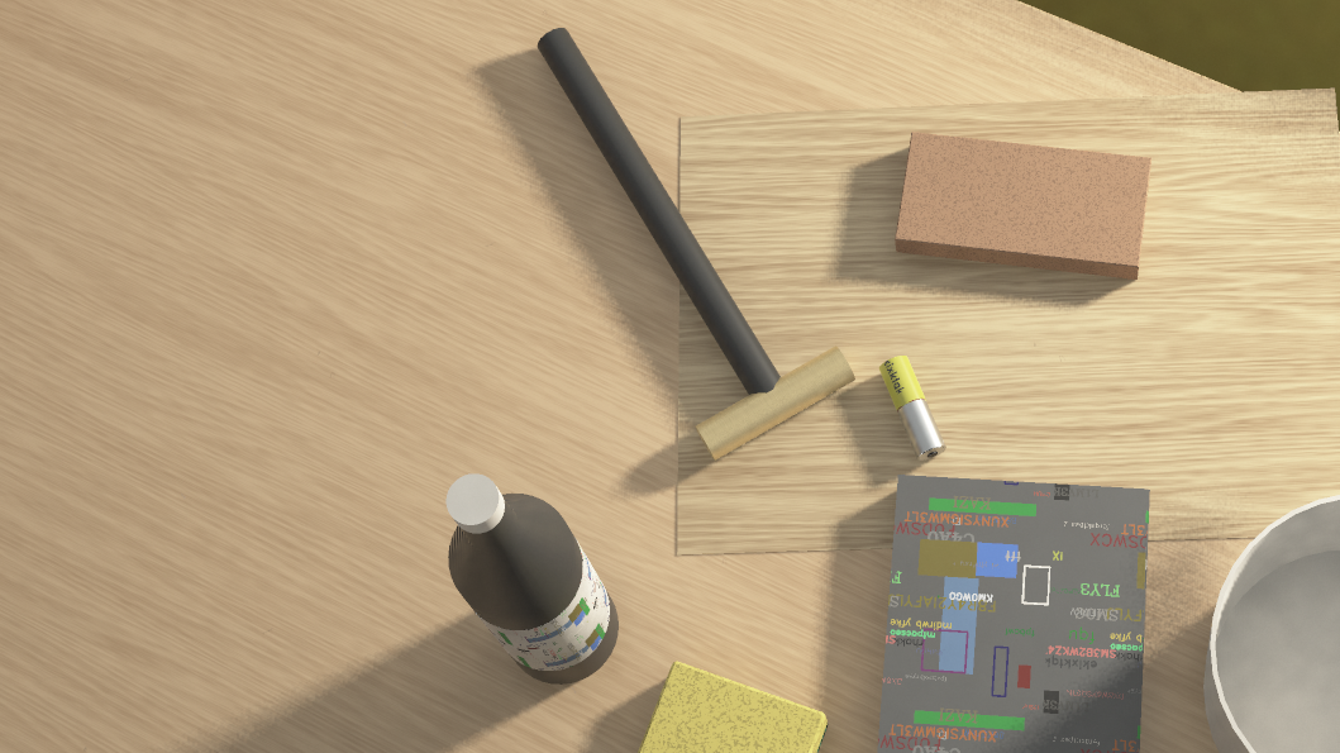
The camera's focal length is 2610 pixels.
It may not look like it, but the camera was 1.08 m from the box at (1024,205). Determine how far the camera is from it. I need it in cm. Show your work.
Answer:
Distance from the camera = 108.0 cm (given)
There's nothing to calculate: the depth is 108.0 cm.
